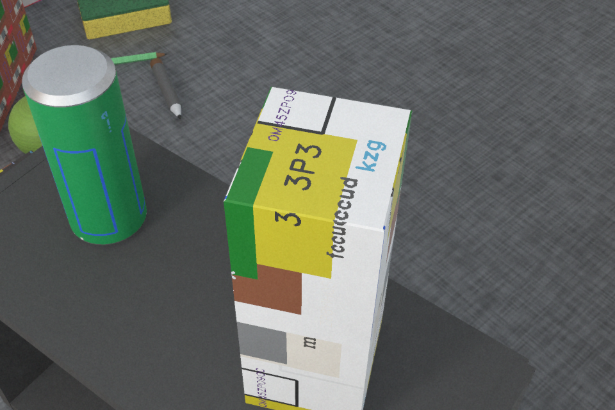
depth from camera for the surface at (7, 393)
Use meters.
0.697 m
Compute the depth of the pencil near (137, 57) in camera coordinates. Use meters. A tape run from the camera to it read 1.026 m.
1.026 m
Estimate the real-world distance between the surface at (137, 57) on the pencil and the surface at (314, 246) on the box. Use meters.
0.749 m
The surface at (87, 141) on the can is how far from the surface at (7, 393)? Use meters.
0.332 m
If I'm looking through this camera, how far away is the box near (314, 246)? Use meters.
0.341 m
